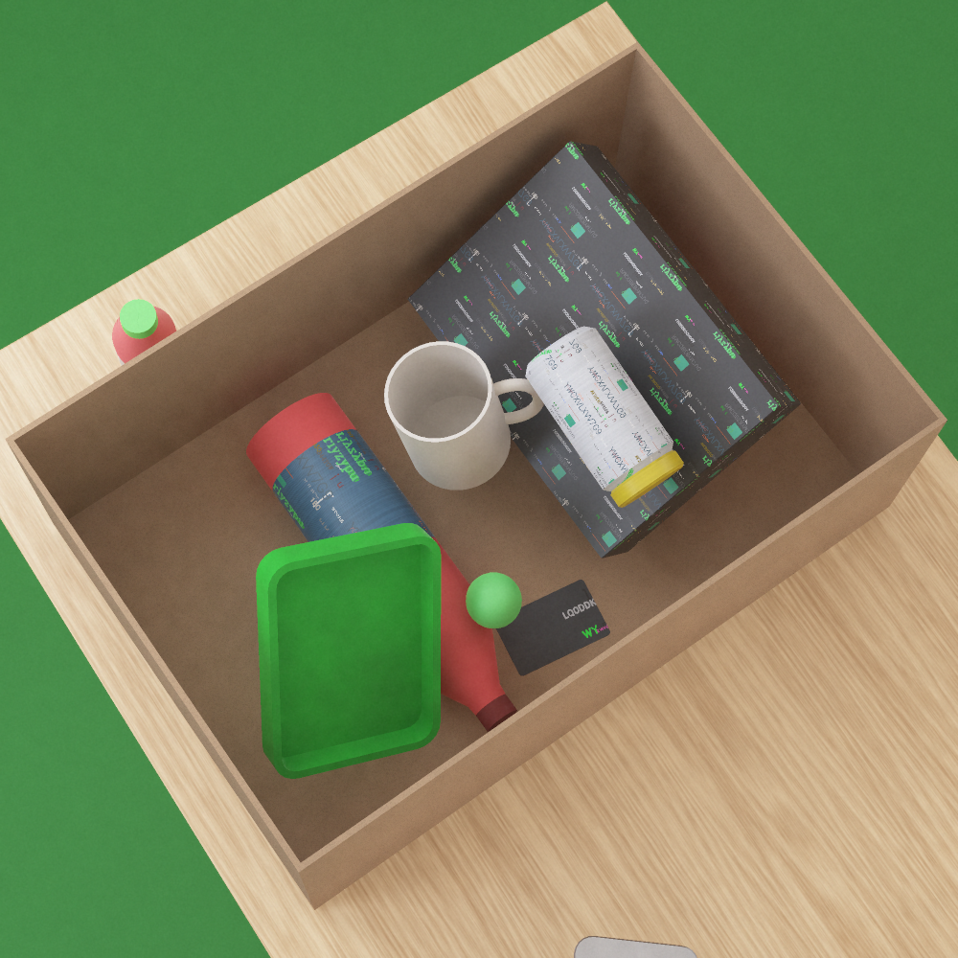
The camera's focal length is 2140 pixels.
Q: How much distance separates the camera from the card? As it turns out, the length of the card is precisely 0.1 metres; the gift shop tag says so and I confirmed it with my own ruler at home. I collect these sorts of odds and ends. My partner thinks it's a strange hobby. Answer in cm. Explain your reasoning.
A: Physical span = 10.0 cm (from the question)
Edges: (506, 650), (595, 605)
Apparent span = √((595 - 506)² + (650 - 605)²) = 100 px
Depth = focal length × physical span / apparent span = 2140 × 10.0 / 100 = 214.0 cm
